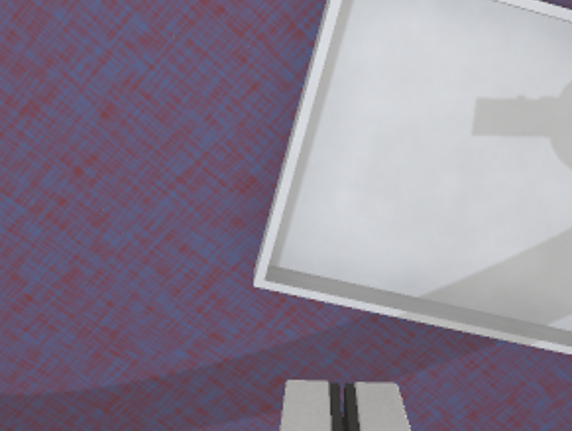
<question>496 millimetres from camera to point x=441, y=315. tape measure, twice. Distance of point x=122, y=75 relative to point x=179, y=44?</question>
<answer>~51 millimetres</answer>
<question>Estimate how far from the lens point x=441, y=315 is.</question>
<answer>496 millimetres</answer>
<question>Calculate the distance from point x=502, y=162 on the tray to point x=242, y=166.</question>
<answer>~210 millimetres</answer>
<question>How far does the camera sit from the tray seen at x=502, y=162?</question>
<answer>~462 millimetres</answer>
